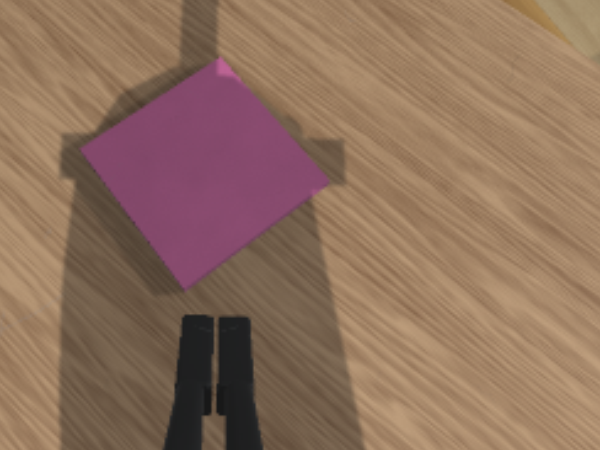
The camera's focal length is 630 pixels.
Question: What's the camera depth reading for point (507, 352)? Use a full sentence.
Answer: The z-distance from the camera to point (507, 352) is 0.266 m.

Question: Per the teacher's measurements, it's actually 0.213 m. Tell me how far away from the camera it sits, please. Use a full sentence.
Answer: The camera sees point (507, 352) at a depth of 0.213 m.

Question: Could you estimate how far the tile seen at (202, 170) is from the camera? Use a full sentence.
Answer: Relative to the camera, the tile seen at (202, 170) sits at a depth of 0.213 m.

